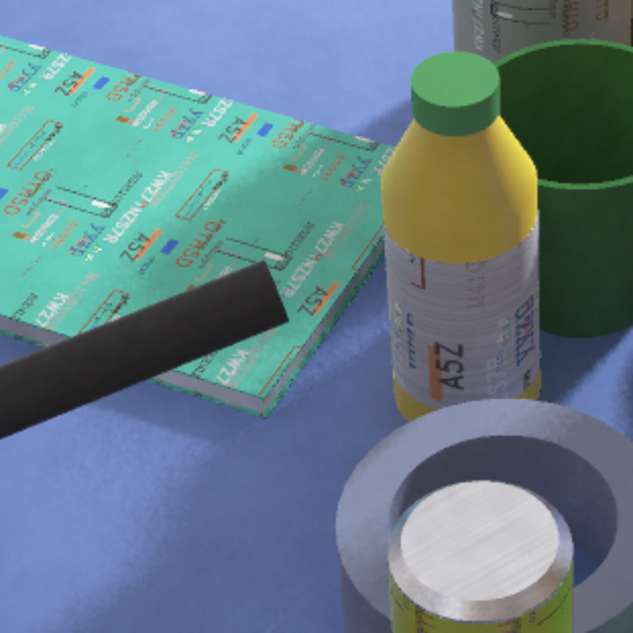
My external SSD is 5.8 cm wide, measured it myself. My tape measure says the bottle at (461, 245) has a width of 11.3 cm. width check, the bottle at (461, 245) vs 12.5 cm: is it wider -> Nope.
